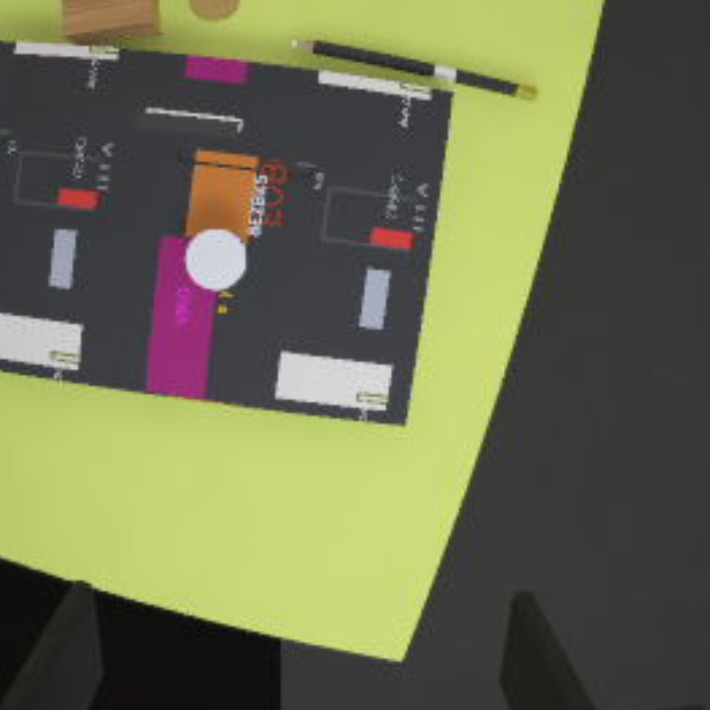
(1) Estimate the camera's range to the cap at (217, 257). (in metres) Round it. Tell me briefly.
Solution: 0.31 metres.
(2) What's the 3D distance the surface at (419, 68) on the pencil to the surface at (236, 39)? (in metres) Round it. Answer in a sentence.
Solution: It's about 0.09 metres.
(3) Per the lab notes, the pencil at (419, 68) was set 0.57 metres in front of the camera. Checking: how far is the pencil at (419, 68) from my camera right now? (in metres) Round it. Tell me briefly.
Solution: 0.57 metres.
